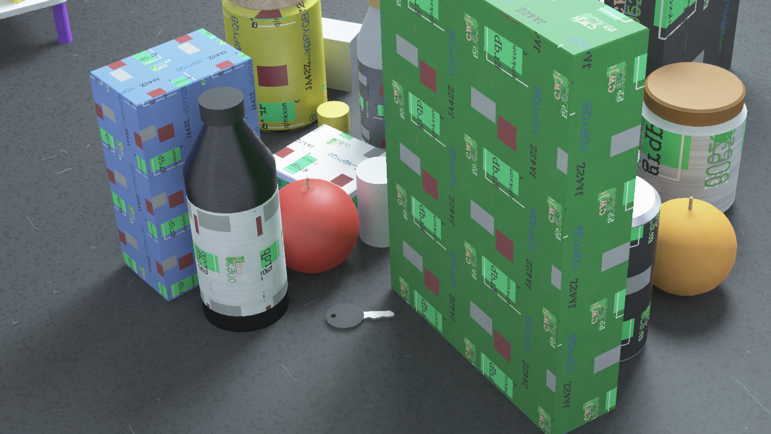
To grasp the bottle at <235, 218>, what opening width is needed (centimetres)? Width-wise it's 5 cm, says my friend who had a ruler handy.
5 cm
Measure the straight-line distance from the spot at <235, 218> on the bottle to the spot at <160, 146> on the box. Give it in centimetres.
6.1 cm
